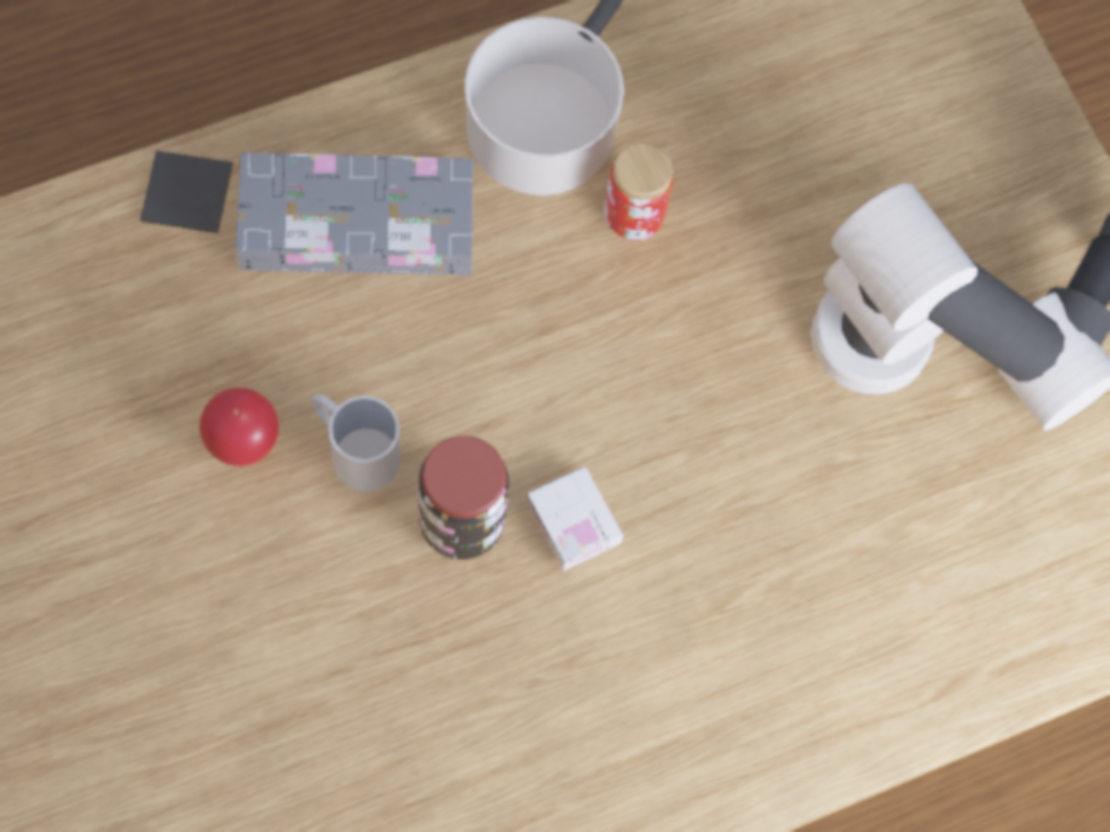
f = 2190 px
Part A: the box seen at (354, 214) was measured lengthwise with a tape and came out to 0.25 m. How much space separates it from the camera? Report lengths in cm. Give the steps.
Real size ≈ 25.0 cm, as given
Edge pixels: (238, 211), (471, 217)
Size in pixels = sqrt((471 - 238)^2 + (217 - 211)^2) = 233 px
Depth = focal length * real size / size in pixels = 2190 * 25.0 / 233 = 235.0 cm
